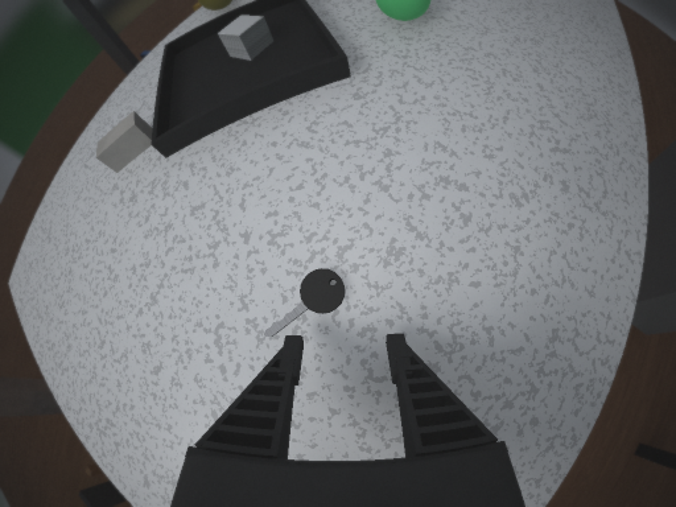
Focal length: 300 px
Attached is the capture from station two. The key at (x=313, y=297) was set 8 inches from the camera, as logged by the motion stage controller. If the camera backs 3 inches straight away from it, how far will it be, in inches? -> 11 inches
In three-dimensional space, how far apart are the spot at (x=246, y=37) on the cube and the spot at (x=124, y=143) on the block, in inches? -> approx. 7.1 inches
